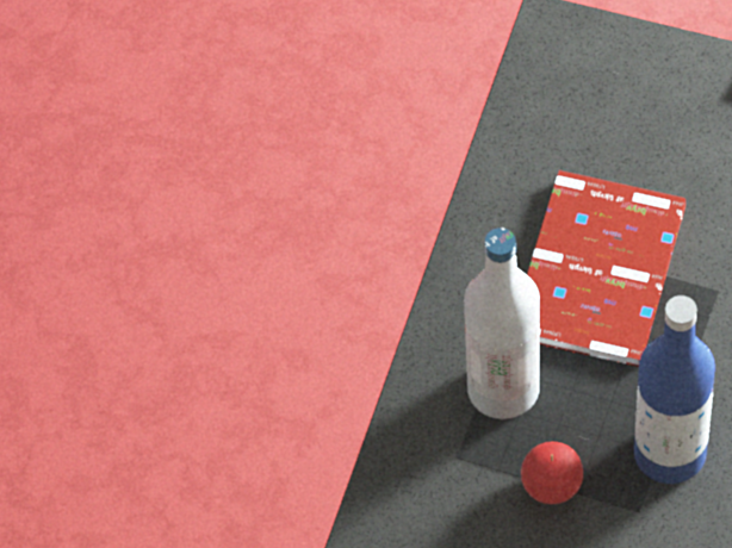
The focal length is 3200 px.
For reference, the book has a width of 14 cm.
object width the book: 14 cm.
